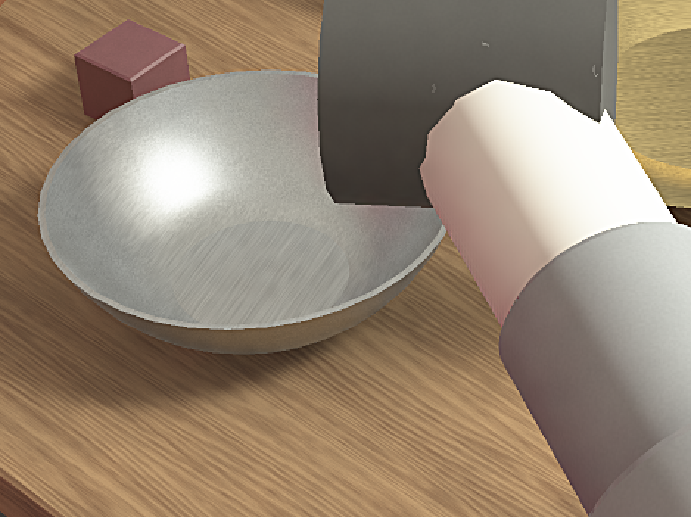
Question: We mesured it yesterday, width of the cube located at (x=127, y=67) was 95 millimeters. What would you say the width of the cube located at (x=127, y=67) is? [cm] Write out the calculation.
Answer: Real size ≈ 9.5 cm (your figure)
No estimate is needed, so the answer is 9.5 cm.
